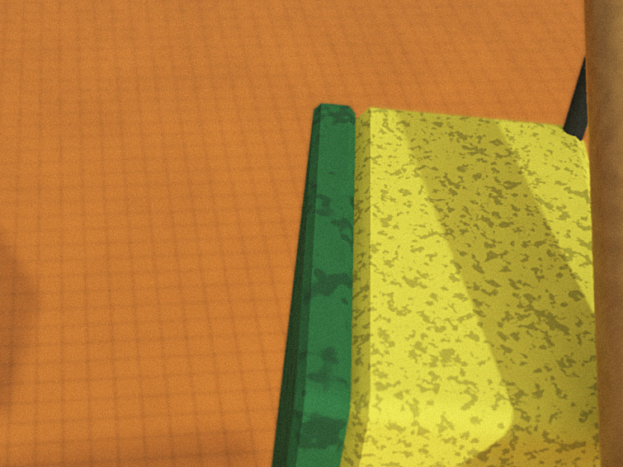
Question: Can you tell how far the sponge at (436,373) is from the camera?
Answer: 0.126 m

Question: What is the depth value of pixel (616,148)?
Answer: 0.126 m

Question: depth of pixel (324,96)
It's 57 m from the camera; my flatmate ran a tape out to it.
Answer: 57 m can't be right. It looks like about 0.612 m.

